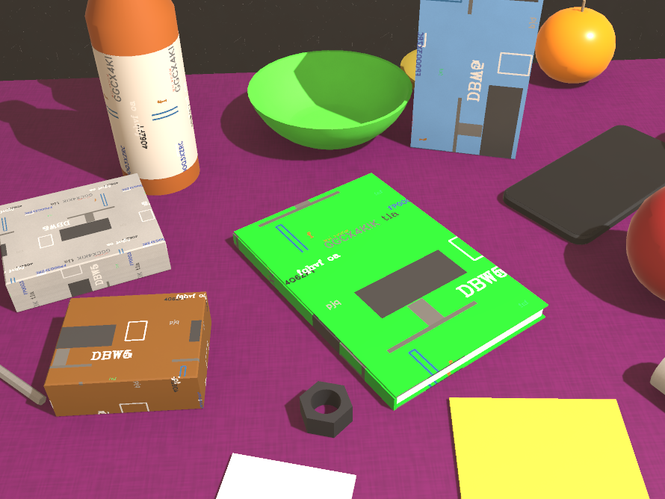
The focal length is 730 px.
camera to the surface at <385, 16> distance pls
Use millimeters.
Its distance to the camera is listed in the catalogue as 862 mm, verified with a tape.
862 mm.
